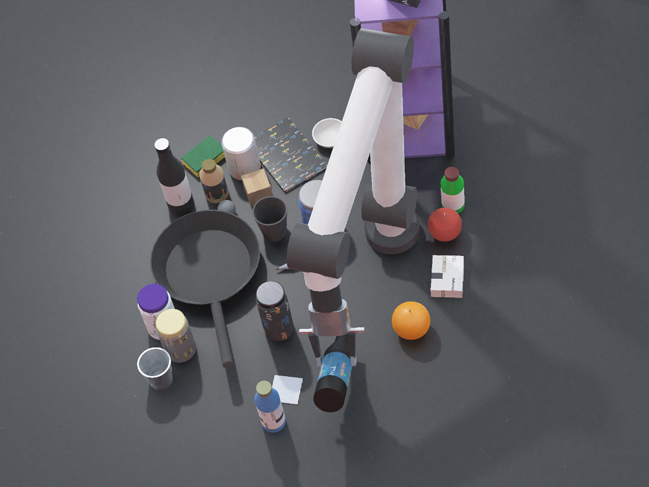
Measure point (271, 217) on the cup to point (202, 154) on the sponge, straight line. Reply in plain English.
Around 0.24 m.

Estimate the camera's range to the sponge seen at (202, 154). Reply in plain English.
That's 3.36 m.

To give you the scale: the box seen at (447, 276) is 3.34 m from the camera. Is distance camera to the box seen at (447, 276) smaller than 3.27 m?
Nope

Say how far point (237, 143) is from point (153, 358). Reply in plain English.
0.56 m

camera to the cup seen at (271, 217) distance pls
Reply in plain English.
It's 3.49 m away.

